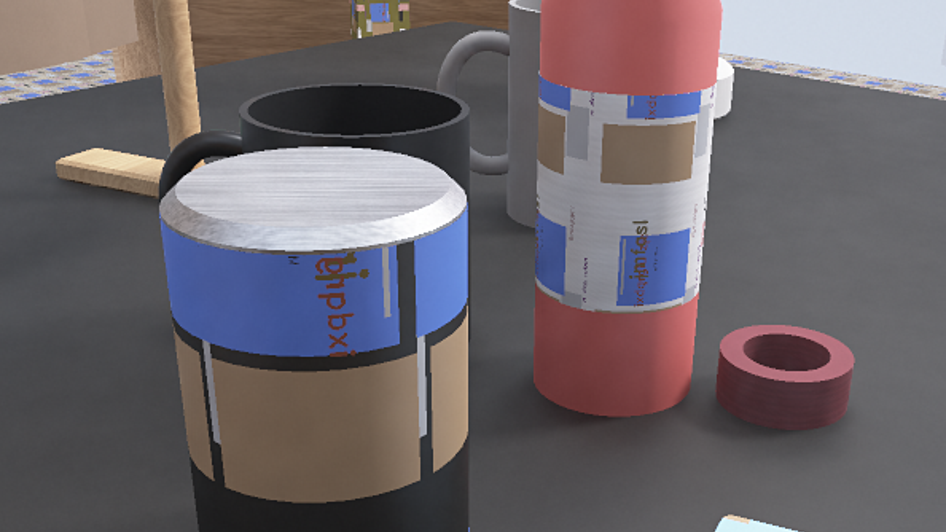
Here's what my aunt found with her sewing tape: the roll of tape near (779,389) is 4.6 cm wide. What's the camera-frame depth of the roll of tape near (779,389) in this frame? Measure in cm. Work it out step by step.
Physical span ≈ 4.6 cm (as stated)
Edges: (718, 368), (849, 386)
Span in the image = √((849 − 718)² + (386 − 368)²) = 132 px
Focal length ≈ 1140 px
Distance from the camera = focal length × physical span / span in the image = 1140 × 4.6 / 132 = 39.7 cm
